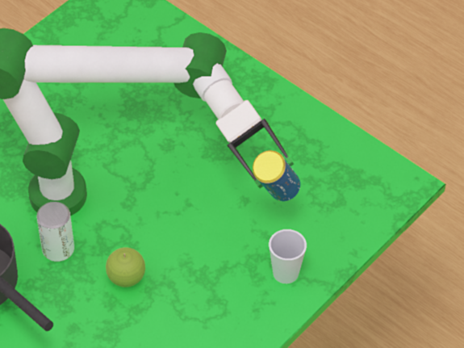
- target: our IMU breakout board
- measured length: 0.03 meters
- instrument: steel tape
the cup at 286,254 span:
0.11 meters
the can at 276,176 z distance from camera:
2.85 meters
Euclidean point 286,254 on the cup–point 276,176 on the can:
0.22 meters
